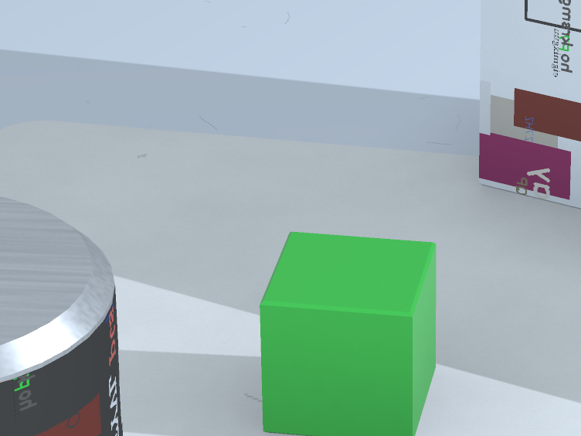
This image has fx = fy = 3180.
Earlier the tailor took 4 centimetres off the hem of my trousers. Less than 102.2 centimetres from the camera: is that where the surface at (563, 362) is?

Yes.

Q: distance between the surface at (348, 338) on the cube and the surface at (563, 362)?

6.9 centimetres.

